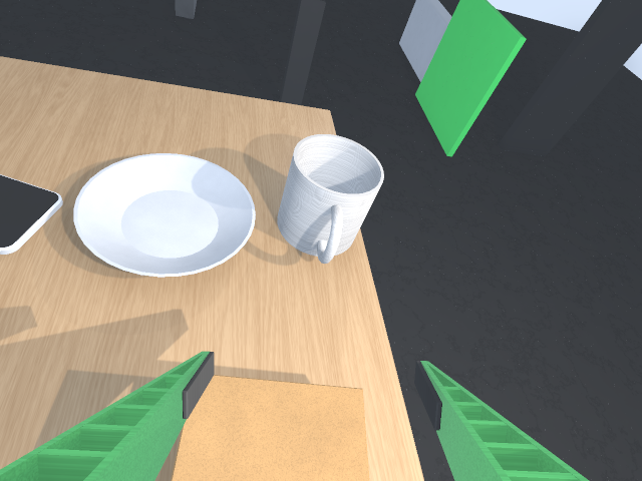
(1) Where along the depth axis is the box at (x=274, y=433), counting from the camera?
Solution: 8.8 inches.
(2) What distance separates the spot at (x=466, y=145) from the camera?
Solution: 92 inches.
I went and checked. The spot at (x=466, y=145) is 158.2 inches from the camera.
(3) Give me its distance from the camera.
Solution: 158.2 inches.
